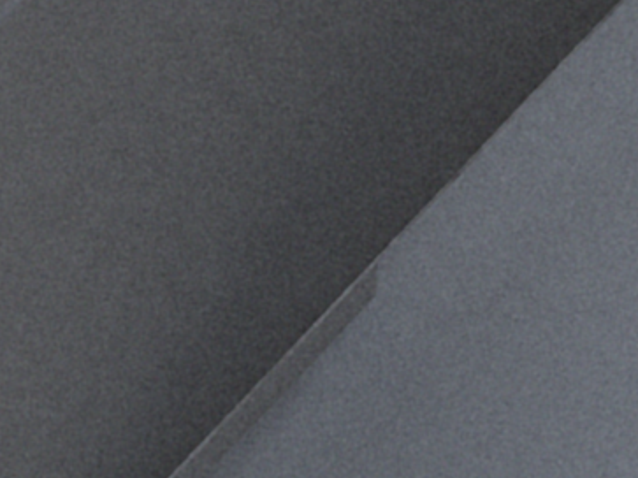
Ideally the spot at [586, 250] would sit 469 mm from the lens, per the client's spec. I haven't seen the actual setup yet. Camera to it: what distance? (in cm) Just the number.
71
